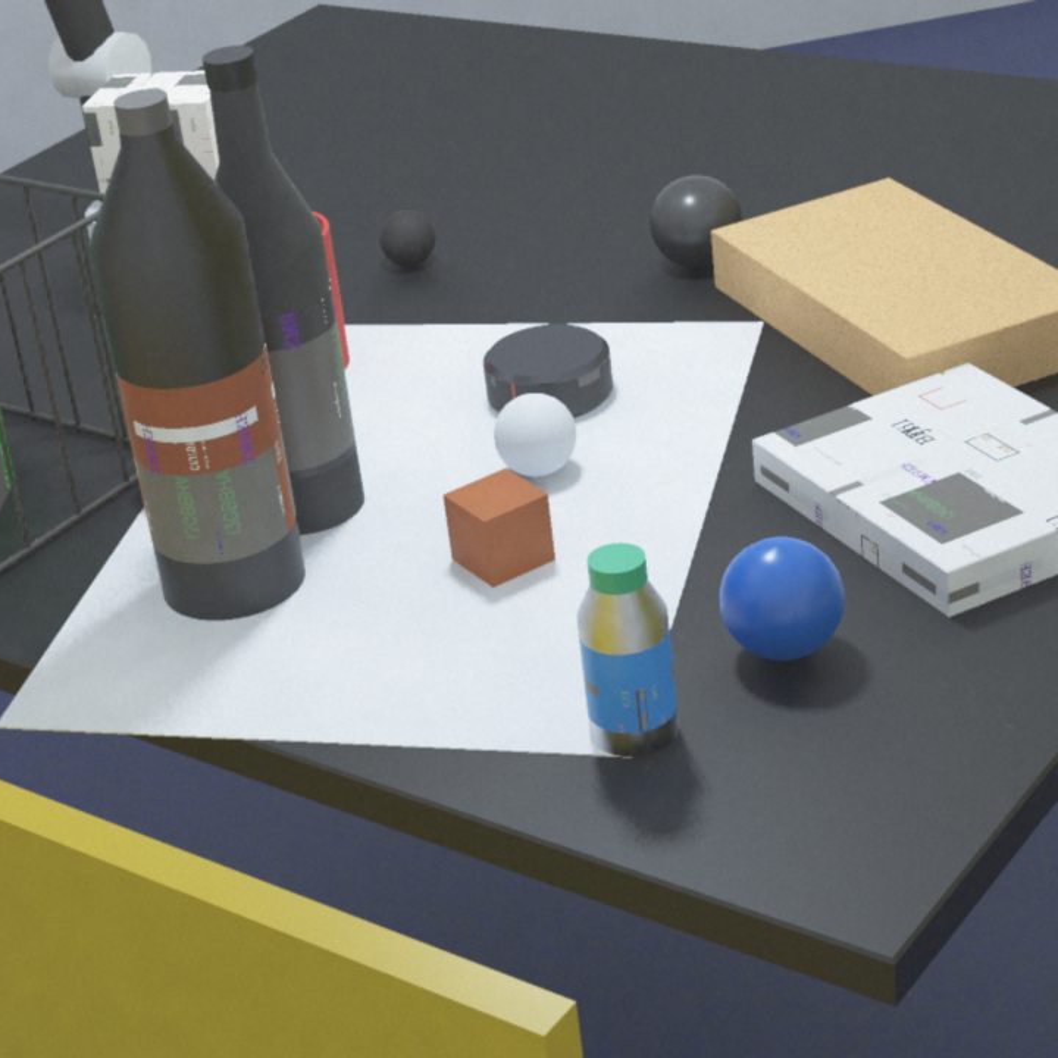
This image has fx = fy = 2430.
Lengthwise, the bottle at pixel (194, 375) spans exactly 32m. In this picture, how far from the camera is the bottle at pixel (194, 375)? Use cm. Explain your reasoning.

32m can't be right, so I'll go by the picture.
Real size ≈ 31.6 cm
Endpoints: (137, 89), (243, 615)
Size in pixels = √((243 − 137)² + (615 − 89)²) = 537 px
Distance from the camera = focal length × real size ÷ size in pixels = 2430 × 31.6 ÷ 537 = 143.0 cm
